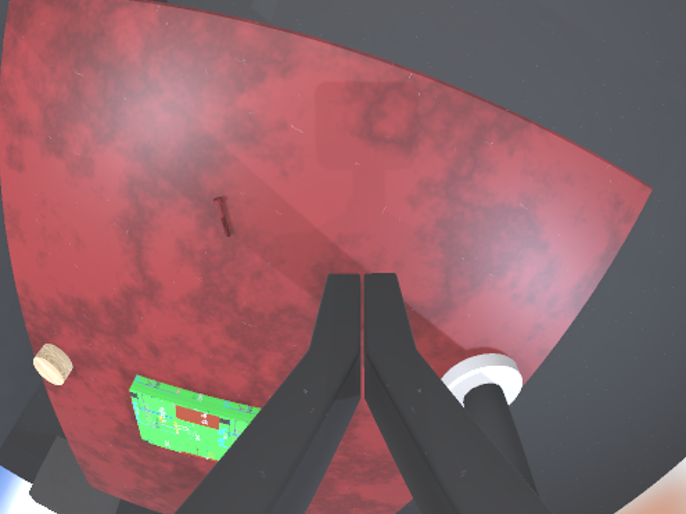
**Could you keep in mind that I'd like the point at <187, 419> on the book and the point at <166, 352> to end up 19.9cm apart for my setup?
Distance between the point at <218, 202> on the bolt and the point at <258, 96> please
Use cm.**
Roughly 8.4cm.

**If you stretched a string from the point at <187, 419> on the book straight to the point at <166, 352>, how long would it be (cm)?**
Roughly 8.8cm.

